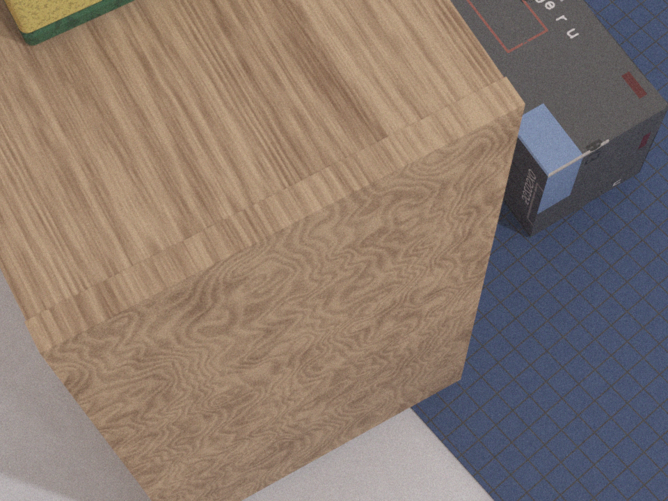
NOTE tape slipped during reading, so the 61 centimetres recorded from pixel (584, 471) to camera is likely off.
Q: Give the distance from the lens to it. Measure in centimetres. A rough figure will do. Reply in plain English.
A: Looks like 62 centimetres.
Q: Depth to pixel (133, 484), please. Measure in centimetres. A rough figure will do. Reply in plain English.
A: 62 centimetres.
